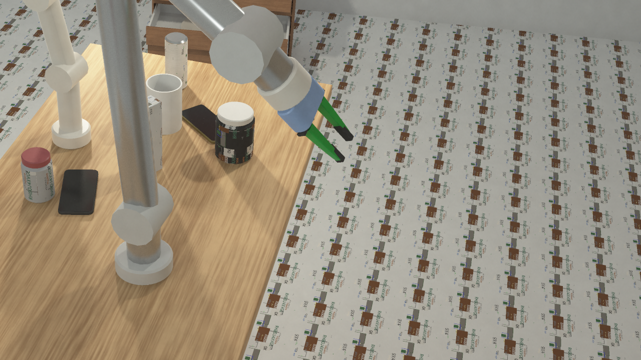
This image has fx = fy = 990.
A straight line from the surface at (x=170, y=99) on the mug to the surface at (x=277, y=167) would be 0.3 metres long.
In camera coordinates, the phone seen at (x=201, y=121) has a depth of 2.3 metres.
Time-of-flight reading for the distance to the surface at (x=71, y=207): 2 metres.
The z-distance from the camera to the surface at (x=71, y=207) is 2 metres.
